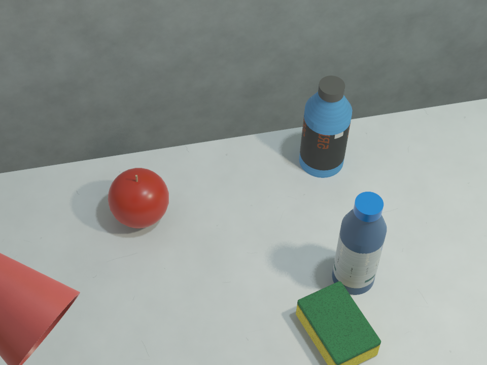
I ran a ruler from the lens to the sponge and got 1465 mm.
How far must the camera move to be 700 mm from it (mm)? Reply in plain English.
That comes to 765 mm.
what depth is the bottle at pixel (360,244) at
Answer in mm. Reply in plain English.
Seen from the camera, the bottle at pixel (360,244) lies at a depth of 1437 mm.
